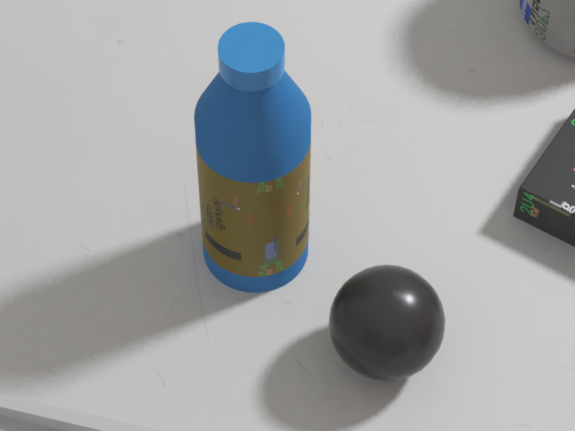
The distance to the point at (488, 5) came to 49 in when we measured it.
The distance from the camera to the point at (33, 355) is 42 in.
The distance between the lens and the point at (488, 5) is 49 in.
